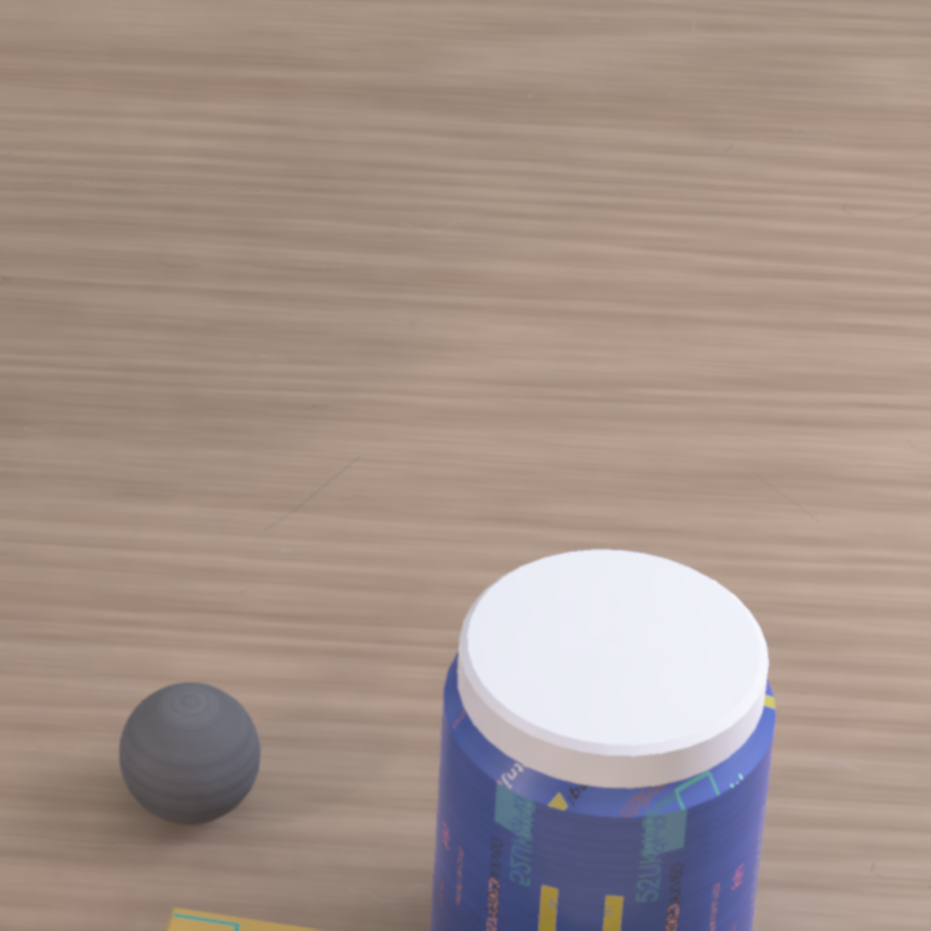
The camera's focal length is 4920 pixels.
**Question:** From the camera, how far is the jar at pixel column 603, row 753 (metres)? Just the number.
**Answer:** 1.24

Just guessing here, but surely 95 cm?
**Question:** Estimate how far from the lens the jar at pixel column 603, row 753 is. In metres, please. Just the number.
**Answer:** 1.24

